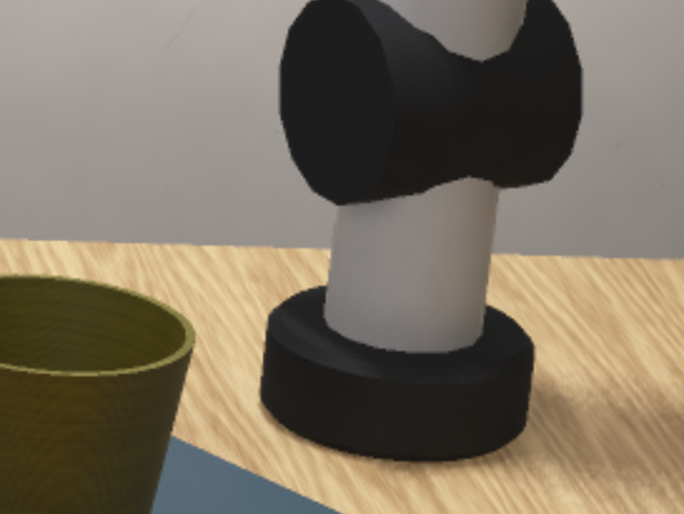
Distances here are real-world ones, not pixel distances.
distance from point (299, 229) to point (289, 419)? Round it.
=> 37 cm
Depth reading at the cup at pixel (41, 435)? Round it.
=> 157 cm
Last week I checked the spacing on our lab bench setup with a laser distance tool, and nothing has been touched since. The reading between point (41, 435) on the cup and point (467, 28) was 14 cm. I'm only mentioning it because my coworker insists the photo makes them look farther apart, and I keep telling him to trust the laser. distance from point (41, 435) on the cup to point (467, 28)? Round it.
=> 14 cm
